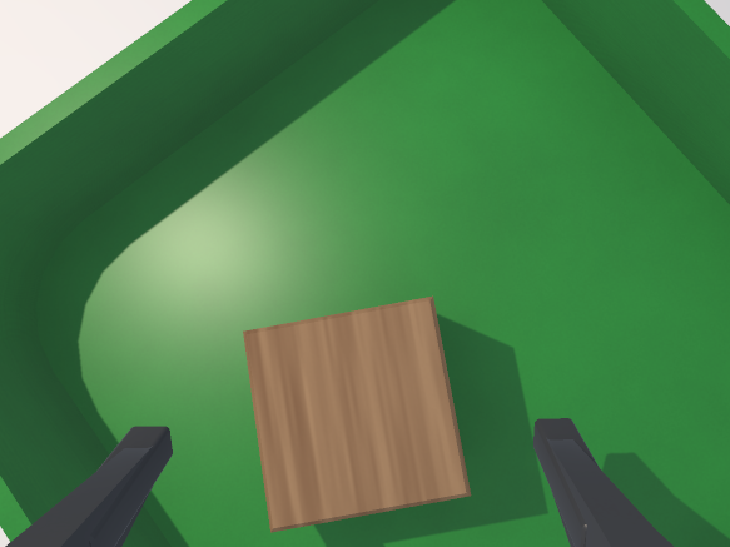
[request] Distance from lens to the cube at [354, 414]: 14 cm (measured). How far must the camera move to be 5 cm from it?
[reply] That would be 9 cm.
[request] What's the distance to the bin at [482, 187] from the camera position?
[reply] That's 19.4 cm.
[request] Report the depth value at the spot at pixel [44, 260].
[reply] That's 20.3 cm.
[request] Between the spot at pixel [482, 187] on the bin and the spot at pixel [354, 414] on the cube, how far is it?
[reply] I get 9.3 cm.
